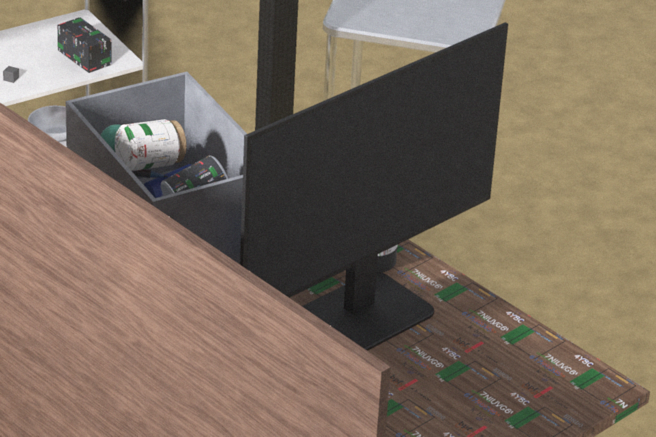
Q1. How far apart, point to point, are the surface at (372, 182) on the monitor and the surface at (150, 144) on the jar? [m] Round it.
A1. 0.5 m

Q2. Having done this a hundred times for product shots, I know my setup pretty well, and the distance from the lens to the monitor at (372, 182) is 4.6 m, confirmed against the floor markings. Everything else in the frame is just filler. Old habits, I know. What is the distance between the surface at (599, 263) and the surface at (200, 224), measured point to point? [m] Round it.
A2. 2.2 m

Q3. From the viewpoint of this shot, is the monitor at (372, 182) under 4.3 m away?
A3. no

